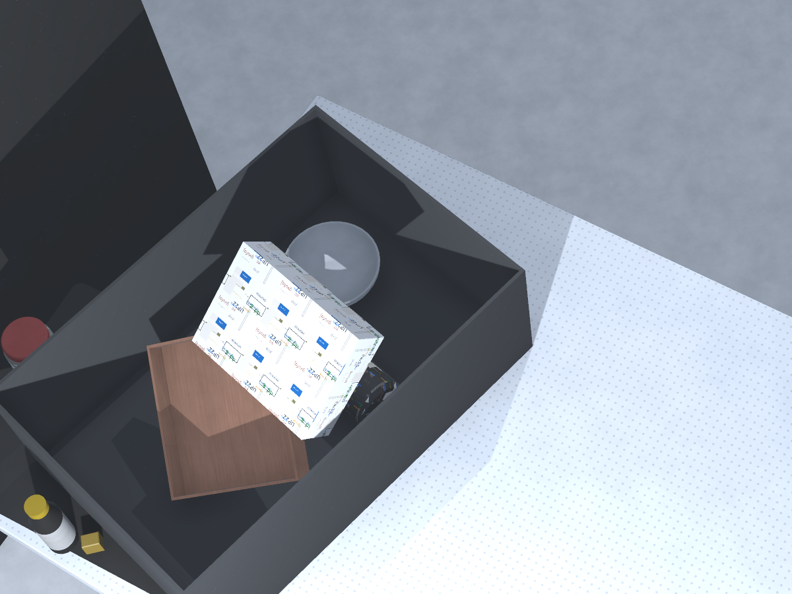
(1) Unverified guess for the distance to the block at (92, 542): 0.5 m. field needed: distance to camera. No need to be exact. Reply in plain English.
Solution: Approximately 2.3 m.
